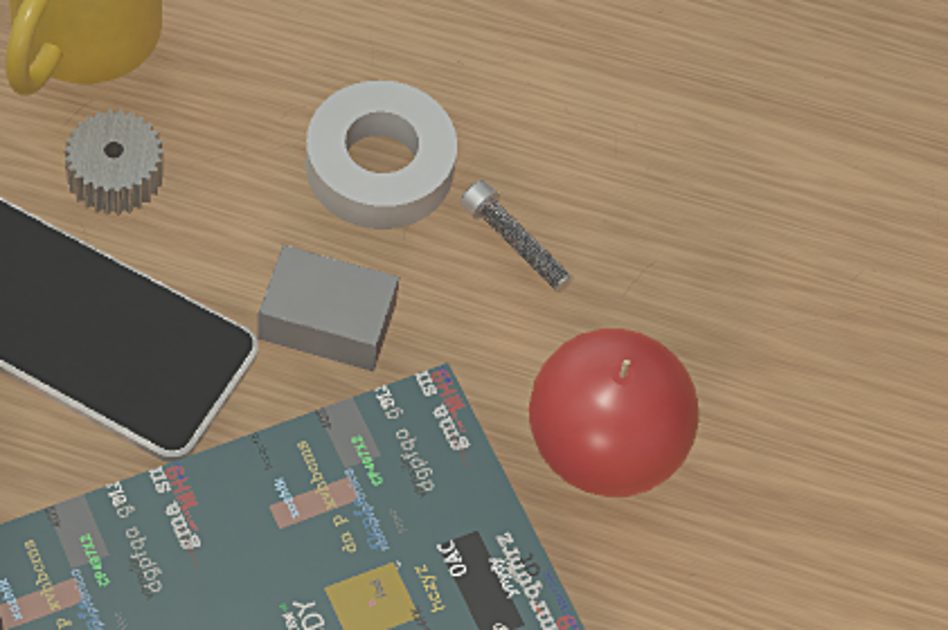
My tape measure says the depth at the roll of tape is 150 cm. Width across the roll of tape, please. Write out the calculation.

Depth = 150.0 cm, as given
Opposite edges: (307, 155), (455, 155)
Size in pixels = 455 - 307 = 148 px
Focal length ~ 2890 px
Actual size = depth * size in pixels / focal length = 150.0 * 148 / 2890 = 7.7 cm
